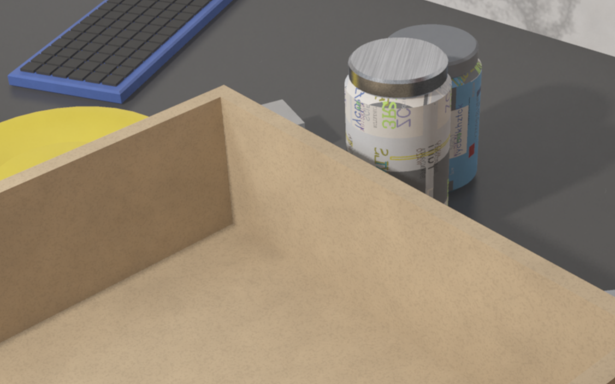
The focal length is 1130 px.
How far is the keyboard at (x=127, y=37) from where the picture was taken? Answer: 118.8 centimetres
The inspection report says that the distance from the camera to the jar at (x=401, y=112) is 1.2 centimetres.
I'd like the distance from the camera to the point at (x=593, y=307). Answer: 63.5 centimetres
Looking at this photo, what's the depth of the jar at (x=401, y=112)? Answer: That 1.2 centimetres doesn't fit this picture. I'd estimate 80.4 centimetres.
